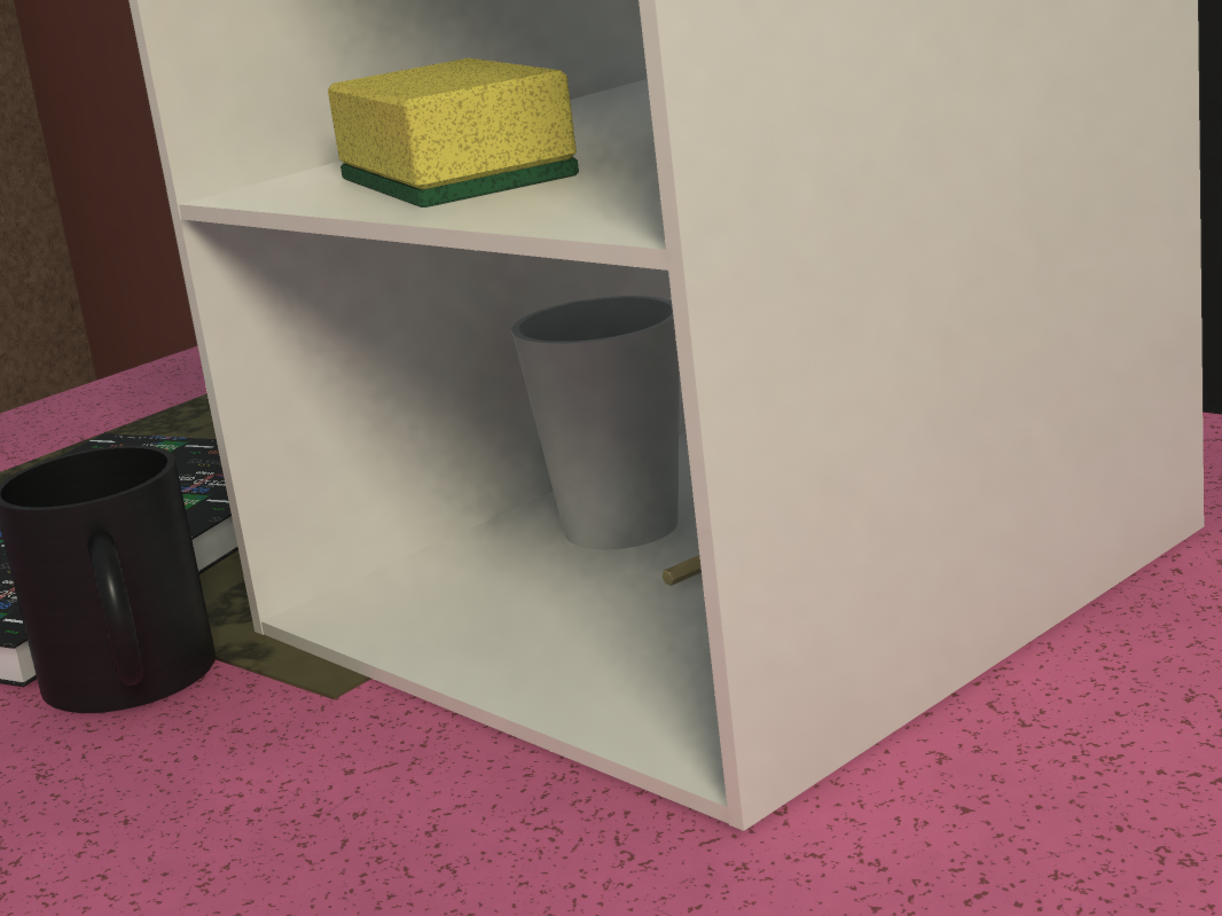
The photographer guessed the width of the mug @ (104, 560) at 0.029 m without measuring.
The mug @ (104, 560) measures 0.069 m across.
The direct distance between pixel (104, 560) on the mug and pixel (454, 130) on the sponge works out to 0.199 m.
